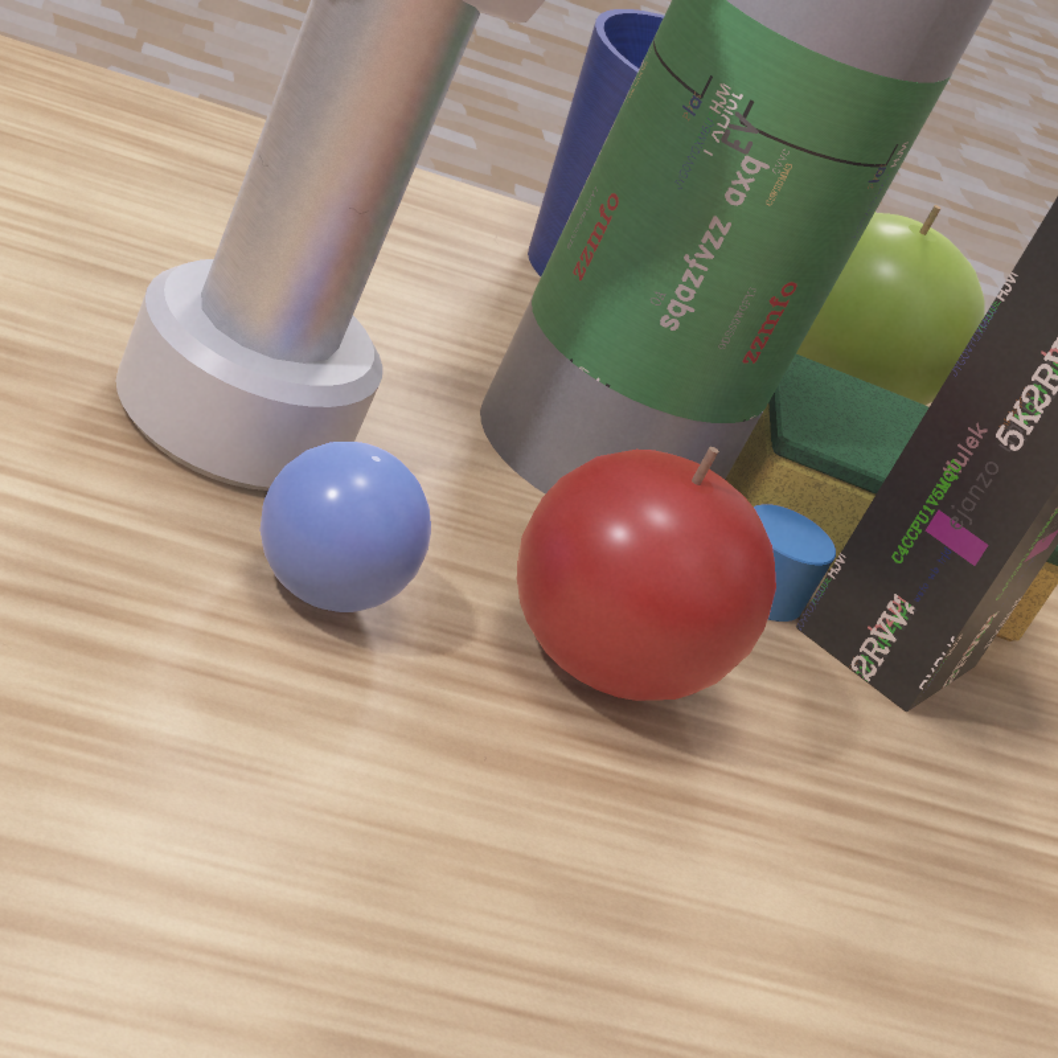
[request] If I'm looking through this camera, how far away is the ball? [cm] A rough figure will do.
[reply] Approx. 53 cm.
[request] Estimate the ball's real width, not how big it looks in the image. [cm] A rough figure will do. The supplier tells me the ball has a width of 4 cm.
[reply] 4 cm.
